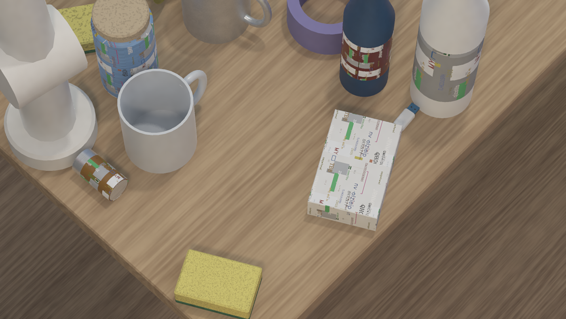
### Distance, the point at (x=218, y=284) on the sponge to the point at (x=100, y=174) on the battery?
20 cm

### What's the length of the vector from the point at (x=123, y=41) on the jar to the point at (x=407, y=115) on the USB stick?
36 cm

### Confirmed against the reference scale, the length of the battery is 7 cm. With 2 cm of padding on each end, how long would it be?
11 cm

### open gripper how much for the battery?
3 cm

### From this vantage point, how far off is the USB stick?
202 cm

